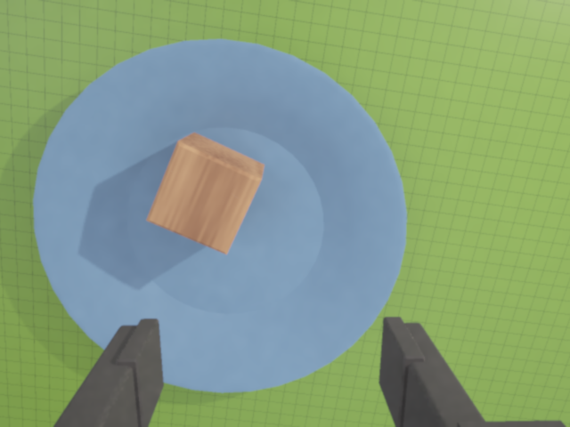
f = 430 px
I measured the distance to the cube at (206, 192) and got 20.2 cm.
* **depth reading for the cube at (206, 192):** 20.2 cm
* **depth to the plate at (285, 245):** 25.5 cm
